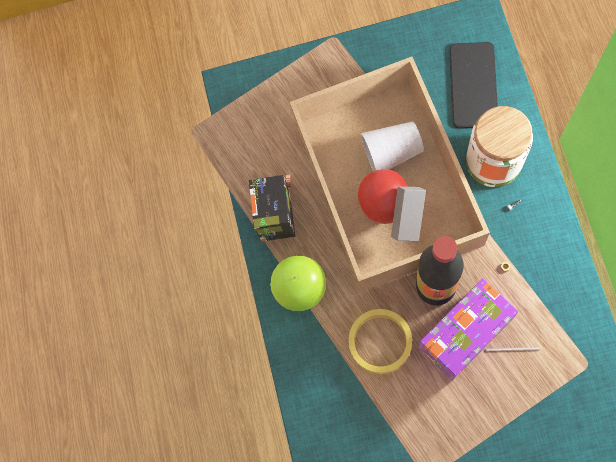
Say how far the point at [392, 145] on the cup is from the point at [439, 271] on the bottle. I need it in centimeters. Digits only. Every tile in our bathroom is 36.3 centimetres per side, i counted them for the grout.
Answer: 25
